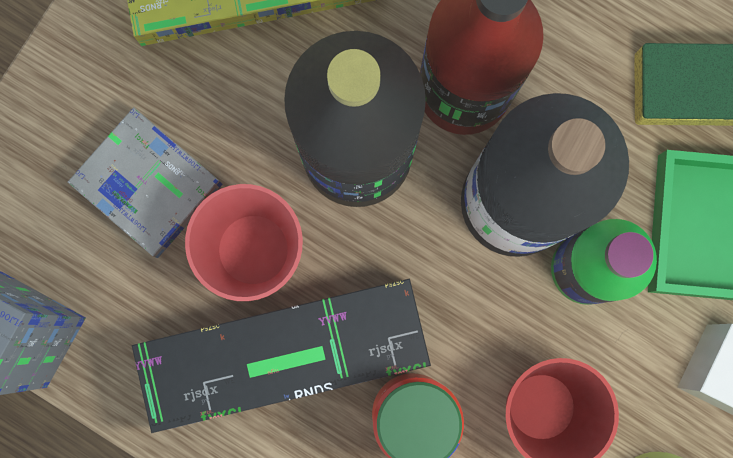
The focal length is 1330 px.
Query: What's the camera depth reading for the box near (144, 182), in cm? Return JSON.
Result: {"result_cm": 102.8}
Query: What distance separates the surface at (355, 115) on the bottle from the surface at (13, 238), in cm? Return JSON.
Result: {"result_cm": 39.6}
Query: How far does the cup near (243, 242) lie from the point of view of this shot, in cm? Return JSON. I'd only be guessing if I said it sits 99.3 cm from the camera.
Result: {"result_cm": 104.8}
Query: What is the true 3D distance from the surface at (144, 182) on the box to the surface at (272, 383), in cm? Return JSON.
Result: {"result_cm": 18.9}
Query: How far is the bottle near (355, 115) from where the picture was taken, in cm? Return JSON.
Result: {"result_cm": 77.6}
